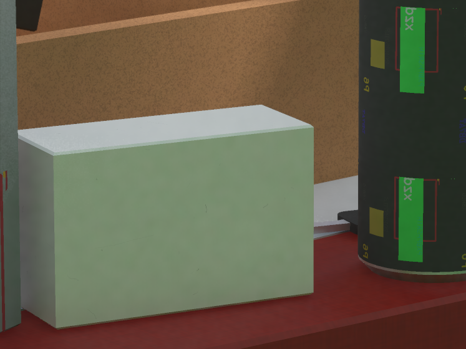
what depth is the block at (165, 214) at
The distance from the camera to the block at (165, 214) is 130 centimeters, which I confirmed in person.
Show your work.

Distance = 130.0 cm (from the question)
There's nothing to calculate: the depth is 130.0 cm.
